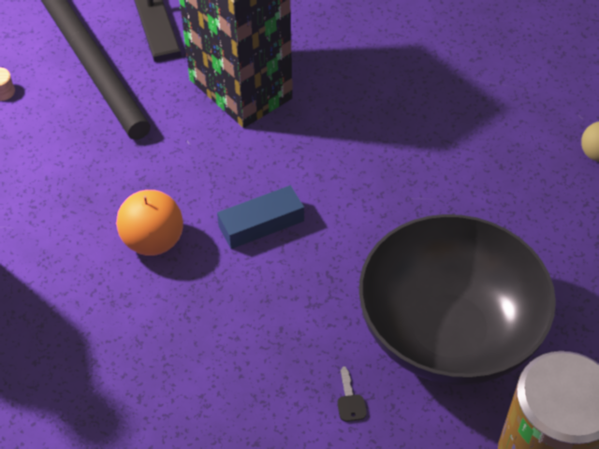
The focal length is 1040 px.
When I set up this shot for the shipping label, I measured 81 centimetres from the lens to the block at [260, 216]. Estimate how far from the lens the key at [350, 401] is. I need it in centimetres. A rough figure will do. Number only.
73

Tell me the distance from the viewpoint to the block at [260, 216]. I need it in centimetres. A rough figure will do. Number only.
81

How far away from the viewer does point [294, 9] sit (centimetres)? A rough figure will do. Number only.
99

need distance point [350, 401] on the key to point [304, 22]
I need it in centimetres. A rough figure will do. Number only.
40

